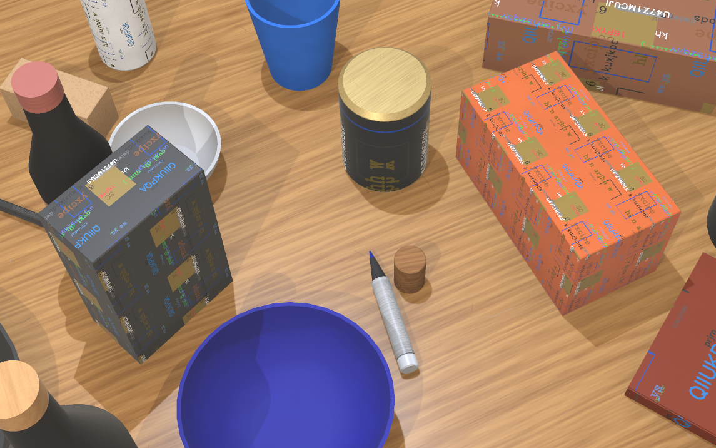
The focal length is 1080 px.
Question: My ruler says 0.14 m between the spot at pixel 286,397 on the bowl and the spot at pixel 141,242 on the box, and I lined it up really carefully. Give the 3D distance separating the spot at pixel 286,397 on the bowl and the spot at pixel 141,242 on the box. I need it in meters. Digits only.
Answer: 0.14

